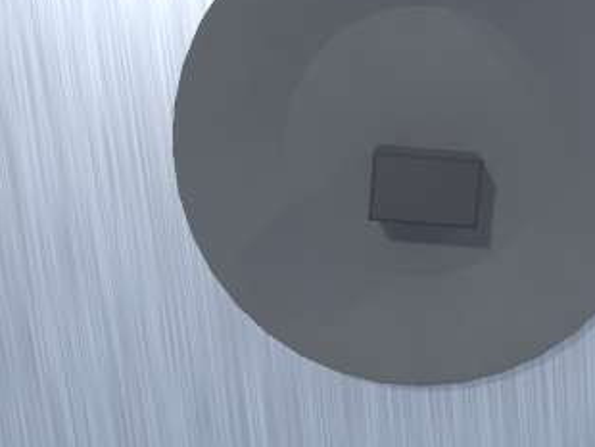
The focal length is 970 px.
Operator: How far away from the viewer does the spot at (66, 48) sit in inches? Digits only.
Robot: 15.8
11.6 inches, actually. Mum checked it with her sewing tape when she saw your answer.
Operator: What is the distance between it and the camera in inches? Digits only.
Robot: 11.6
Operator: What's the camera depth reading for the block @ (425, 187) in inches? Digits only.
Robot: 10.2
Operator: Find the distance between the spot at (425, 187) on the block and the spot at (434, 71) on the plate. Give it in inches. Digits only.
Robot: 1.6
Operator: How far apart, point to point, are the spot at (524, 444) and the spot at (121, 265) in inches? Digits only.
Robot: 5.4
